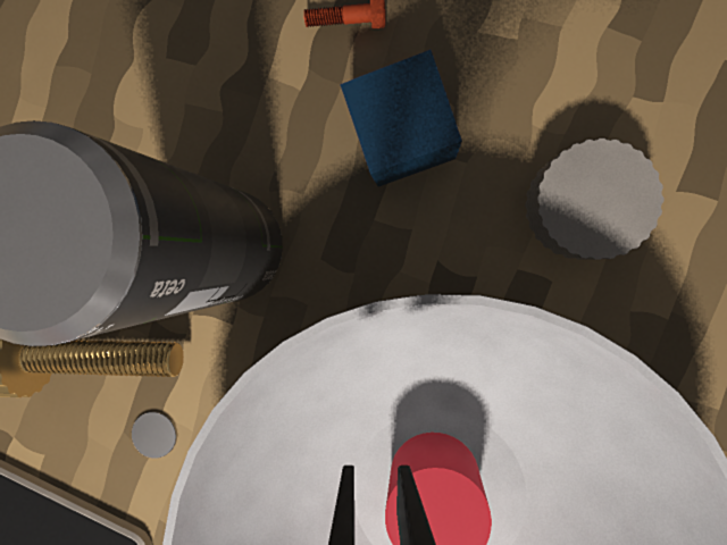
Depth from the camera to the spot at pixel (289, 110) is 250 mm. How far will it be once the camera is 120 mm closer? That comes to 130 mm.
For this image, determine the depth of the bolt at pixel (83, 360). 237 mm from the camera.
